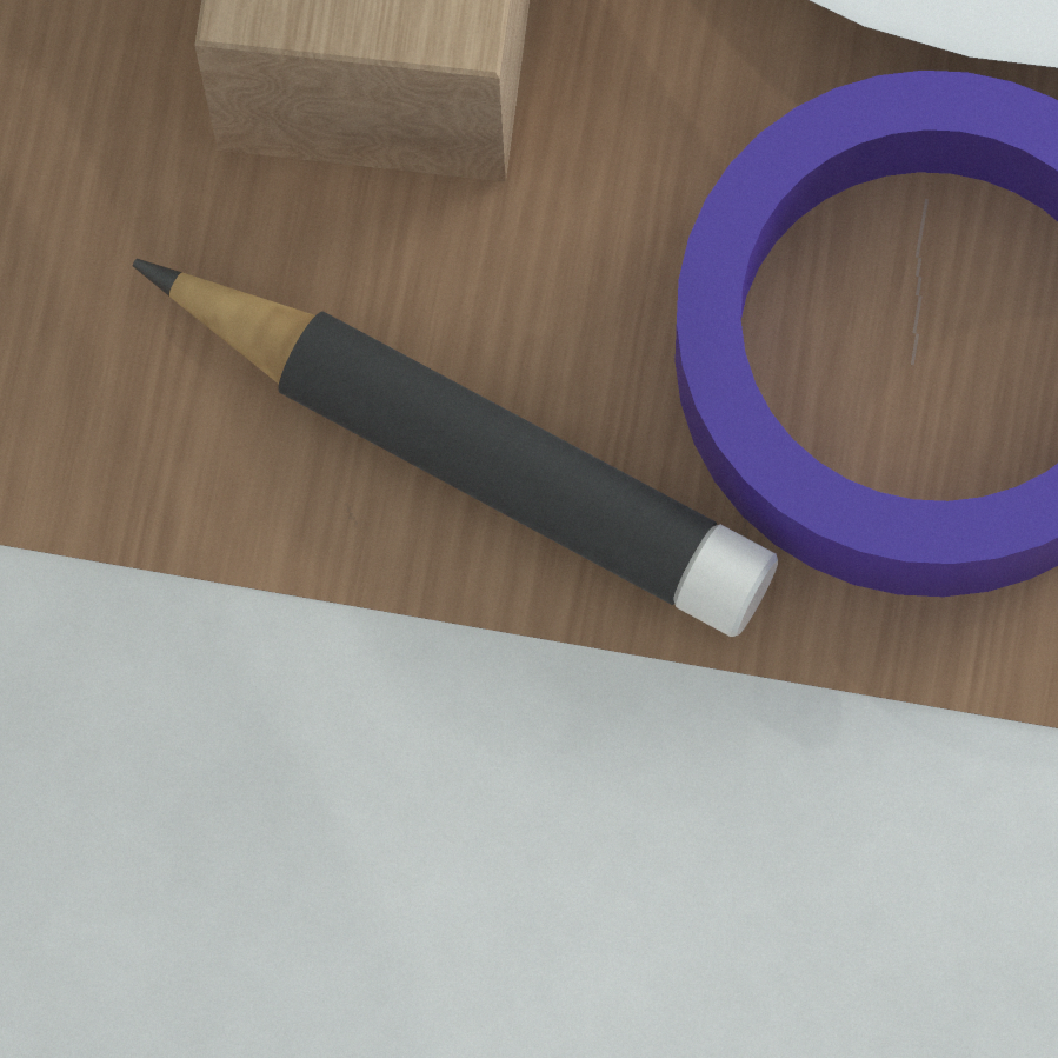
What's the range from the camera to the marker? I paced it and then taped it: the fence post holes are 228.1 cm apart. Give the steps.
Real size ≈ 1.8 cm
Endpoints: (425, 471), (469, 390)
Apparent size = √((469 − 425)² + (471 − 390)²) = 92 px
Focal length ≈ 4880 px
Depth = focal length × real size / apparent size = 4880 × 1.8 / 92 = 95.5 cm
